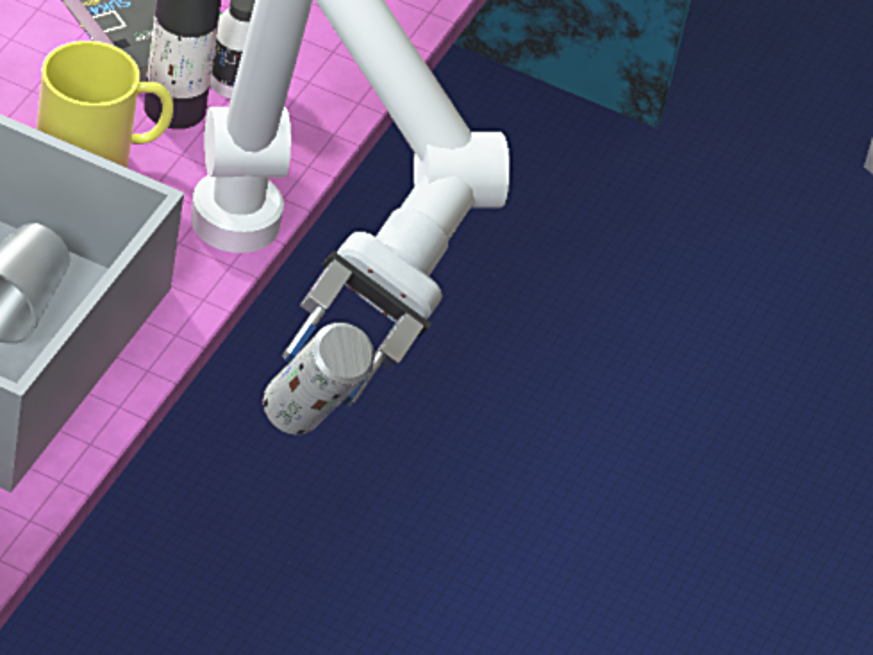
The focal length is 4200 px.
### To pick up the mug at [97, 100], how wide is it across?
It measures about 0.13 meters.

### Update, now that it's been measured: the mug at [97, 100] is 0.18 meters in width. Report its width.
0.18 meters

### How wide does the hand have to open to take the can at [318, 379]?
0.07 meters

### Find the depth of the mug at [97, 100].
It's 5.45 meters away.

